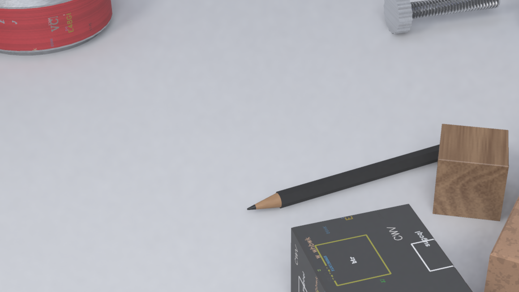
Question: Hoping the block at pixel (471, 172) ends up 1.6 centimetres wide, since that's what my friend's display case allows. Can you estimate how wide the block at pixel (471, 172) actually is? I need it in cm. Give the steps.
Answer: Distance from the camera ~ 39.5 cm
Edge pixels: (437, 168), (507, 176)
Size in pixels = sqrt((507 - 437)**2 + (176 - 168)**2) = 70 px
Focal length ~ 950 px
Physical size = distance from the camera * size in pixels / focal length = 39.5 * 70 / 950 = 2.9 cm
